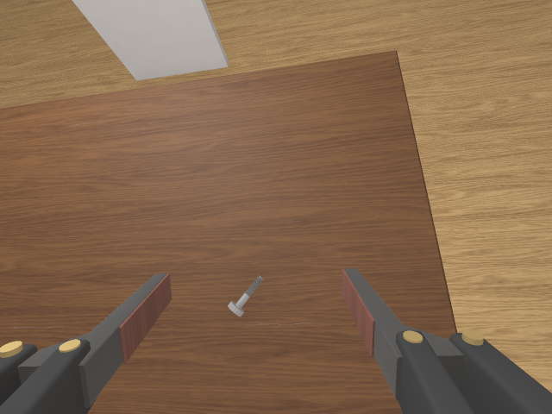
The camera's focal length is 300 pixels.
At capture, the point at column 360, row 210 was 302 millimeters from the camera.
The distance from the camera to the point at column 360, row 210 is 302 millimeters.
